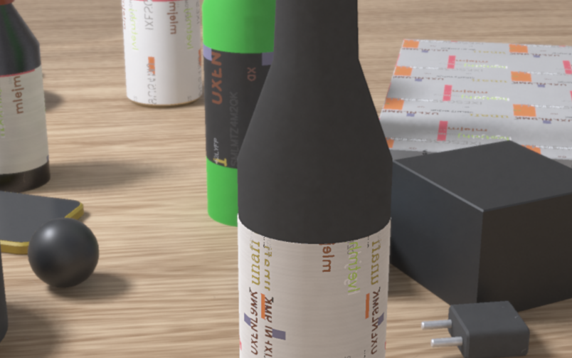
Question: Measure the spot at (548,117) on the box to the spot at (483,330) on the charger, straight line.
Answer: Between the spot at (548,117) on the box and the spot at (483,330) on the charger, the distance is 257 mm.

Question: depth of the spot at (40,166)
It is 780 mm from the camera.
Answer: The distance from the camera to the spot at (40,166) is 780 mm.

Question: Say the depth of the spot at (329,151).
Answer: The distance from the camera to the spot at (329,151) is 400 mm.

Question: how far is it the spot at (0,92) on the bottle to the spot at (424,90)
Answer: A string stretched from the spot at (0,92) on the bottle to the spot at (424,90) would measure 299 mm.

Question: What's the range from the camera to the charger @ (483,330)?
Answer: The camera is separated from the charger @ (483,330) by 551 mm.

